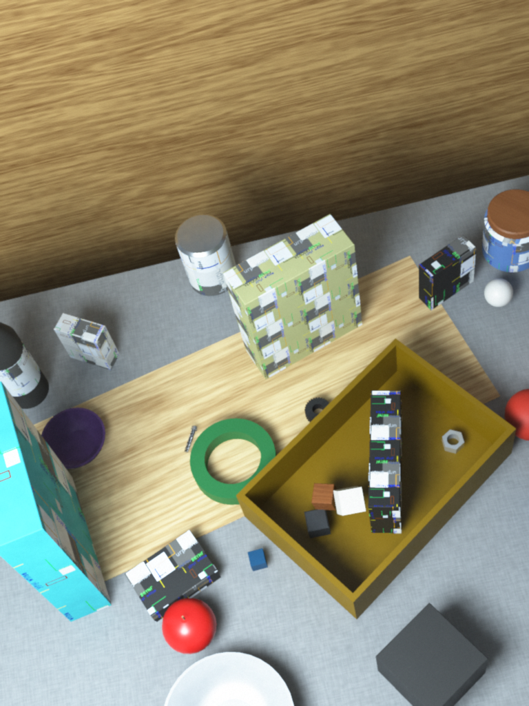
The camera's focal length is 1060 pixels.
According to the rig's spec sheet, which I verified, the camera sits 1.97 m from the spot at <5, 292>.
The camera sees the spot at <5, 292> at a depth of 1.97 m.
